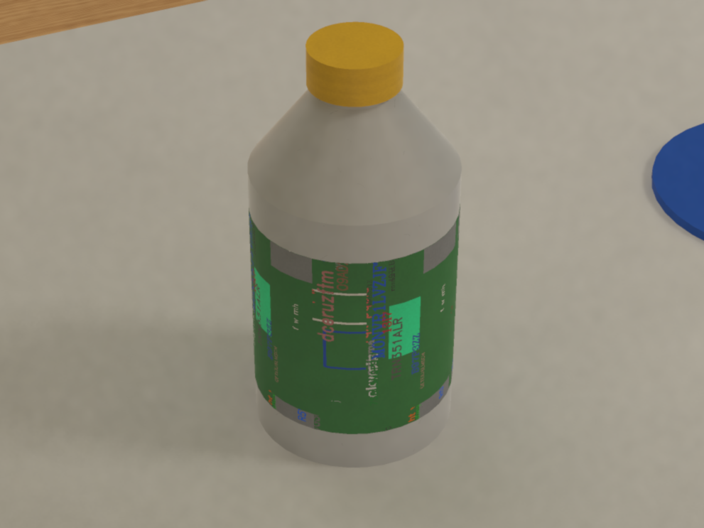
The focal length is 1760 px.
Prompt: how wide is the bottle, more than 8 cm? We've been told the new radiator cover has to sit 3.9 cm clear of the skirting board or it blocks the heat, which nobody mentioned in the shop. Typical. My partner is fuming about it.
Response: no

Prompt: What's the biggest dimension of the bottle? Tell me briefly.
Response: Roughly 15 cm at its longest.

